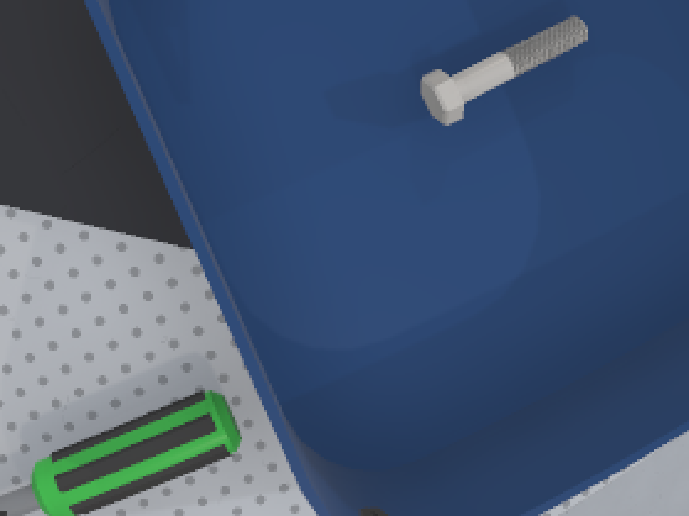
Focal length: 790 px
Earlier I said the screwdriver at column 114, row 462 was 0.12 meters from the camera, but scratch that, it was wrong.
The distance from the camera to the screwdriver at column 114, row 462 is 0.235 meters.
